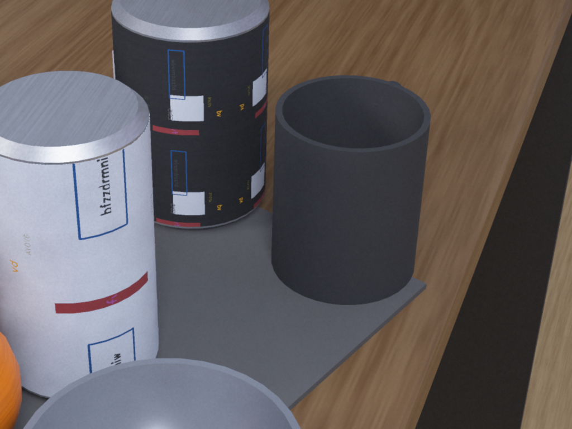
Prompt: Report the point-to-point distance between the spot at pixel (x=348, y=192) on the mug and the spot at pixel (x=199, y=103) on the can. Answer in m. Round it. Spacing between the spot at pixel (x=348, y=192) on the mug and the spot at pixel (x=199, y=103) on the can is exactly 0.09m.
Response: 0.09

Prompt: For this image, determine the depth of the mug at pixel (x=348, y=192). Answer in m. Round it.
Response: 0.54

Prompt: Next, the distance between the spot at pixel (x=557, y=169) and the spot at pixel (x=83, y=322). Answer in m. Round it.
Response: 0.81

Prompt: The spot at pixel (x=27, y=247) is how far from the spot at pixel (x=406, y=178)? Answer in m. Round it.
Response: 0.18

